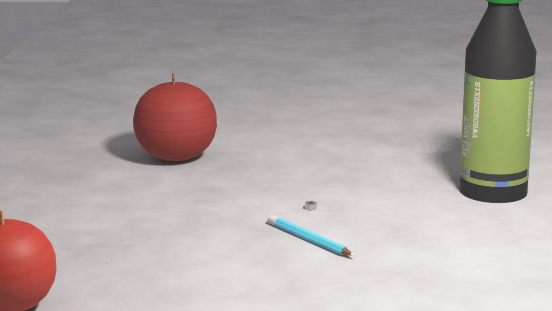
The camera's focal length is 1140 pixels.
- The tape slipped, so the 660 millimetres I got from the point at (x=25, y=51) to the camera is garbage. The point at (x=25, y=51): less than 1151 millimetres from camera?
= no
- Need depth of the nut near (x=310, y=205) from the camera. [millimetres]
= 973
